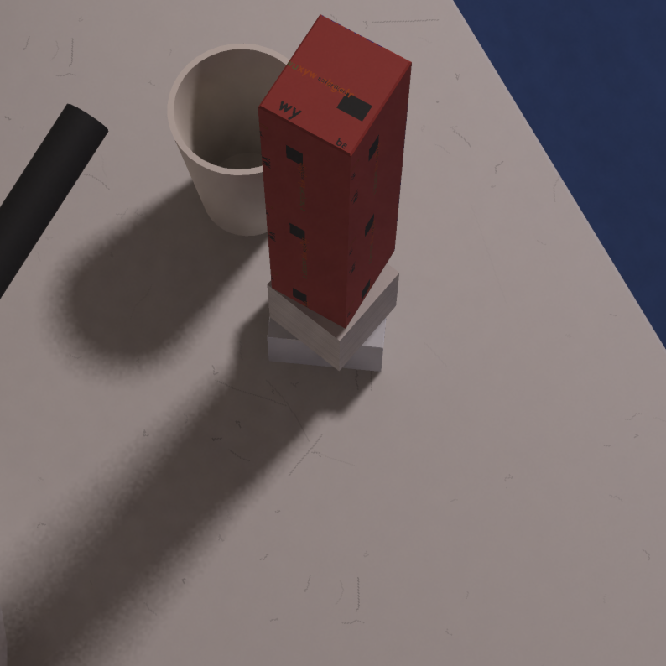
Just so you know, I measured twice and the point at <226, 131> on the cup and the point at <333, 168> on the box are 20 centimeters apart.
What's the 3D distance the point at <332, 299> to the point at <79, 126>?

I get 10.6 centimeters.

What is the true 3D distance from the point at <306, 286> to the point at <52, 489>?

I get 13.9 centimeters.

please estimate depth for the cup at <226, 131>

Depth: 74.1 centimeters.

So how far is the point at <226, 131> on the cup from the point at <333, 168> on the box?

From what you told me, 20 centimeters.

